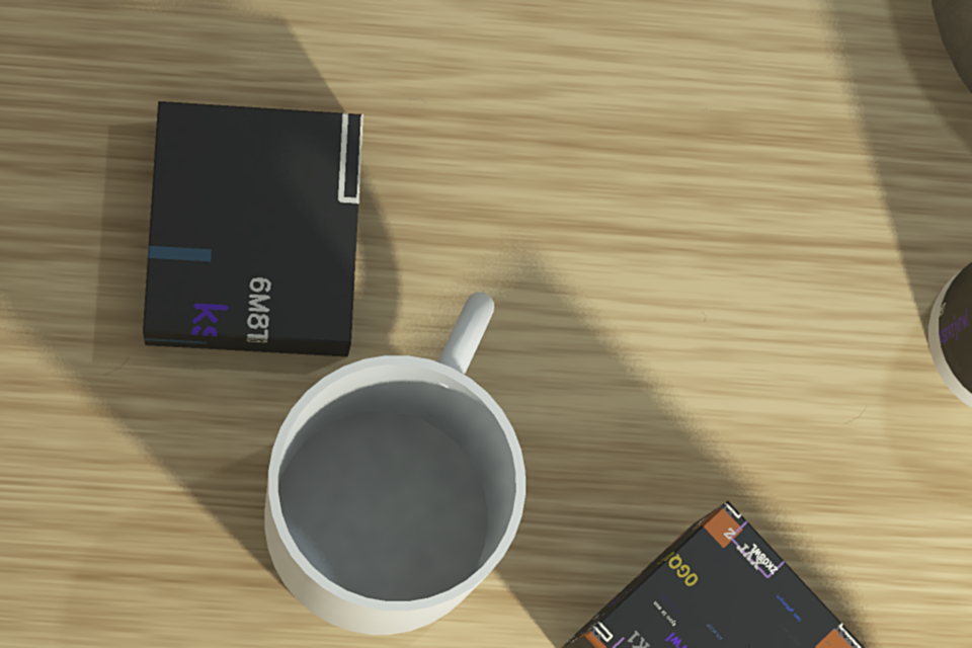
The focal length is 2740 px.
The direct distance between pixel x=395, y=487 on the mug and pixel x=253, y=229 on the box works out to 10.6 cm.
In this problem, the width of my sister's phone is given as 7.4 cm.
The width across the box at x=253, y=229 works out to 7.3 cm.
